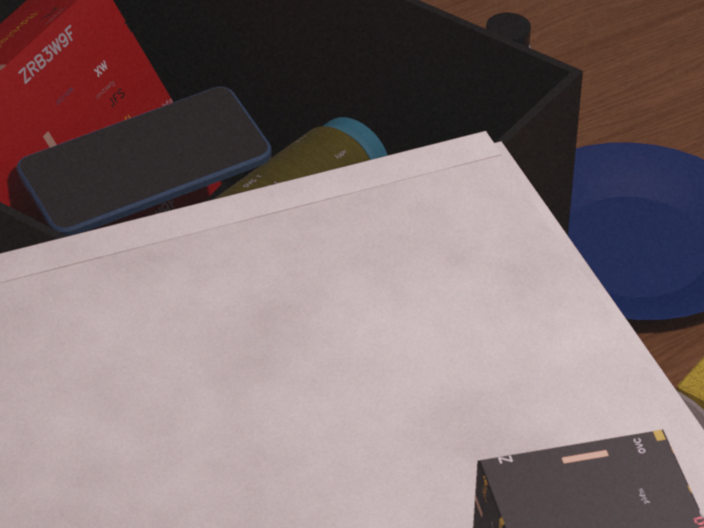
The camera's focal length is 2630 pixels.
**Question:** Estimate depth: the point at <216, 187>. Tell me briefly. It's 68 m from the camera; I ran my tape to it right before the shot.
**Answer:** About 68 inches, going by the photo. Is 68 m a typo?

